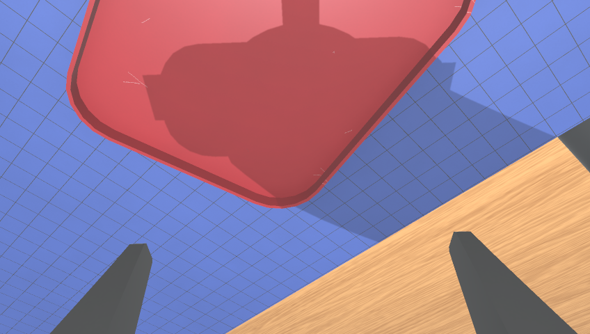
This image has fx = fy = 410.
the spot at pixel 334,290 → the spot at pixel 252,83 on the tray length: 167.3 cm
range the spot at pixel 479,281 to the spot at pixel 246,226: 22.1 cm
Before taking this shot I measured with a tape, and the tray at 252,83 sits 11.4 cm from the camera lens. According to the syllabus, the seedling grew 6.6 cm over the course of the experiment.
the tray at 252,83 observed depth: 11.4 cm
